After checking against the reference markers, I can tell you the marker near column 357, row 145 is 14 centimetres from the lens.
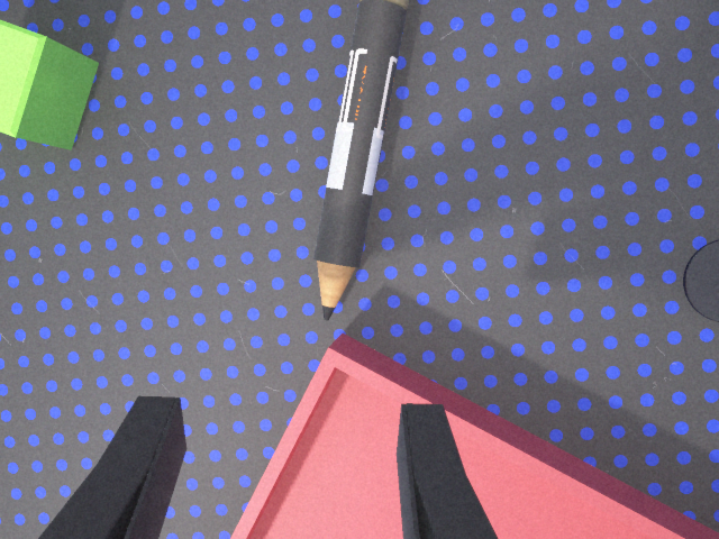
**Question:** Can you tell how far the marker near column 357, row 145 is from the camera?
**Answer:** 14 centimetres

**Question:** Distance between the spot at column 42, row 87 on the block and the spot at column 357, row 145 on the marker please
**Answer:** 7.3 centimetres

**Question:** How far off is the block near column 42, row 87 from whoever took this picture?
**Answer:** 14 centimetres

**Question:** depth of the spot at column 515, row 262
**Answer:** 14.8 centimetres

